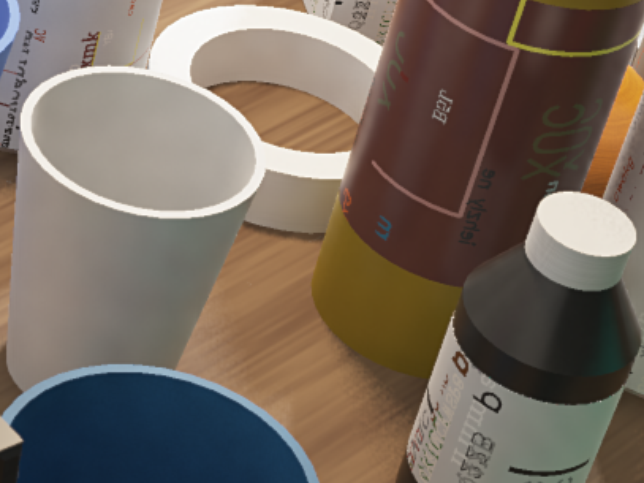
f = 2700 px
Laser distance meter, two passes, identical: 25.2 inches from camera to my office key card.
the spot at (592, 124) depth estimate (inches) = 33.6
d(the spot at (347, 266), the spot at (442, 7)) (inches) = 4.2
